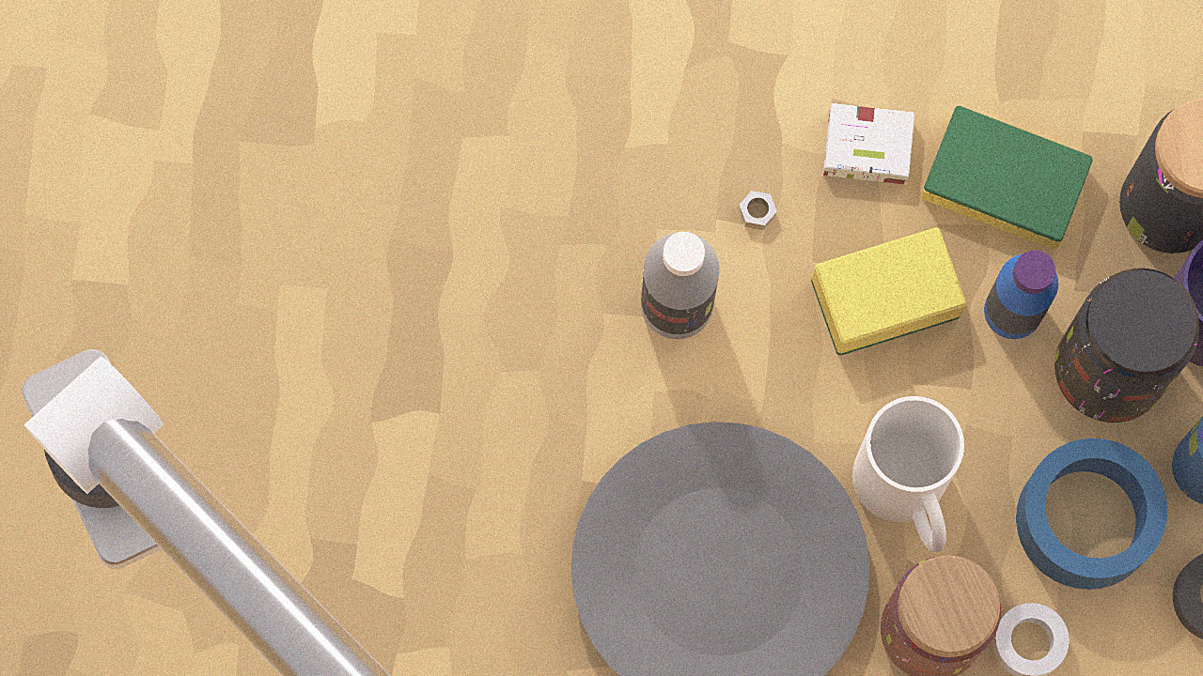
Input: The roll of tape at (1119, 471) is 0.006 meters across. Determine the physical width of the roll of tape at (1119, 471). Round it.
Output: About 0.1 meters, going by the photo. Is 0.006 meters a typo?
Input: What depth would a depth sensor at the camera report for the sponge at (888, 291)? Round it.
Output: 2.4 meters
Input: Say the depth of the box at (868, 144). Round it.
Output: 2.4 meters
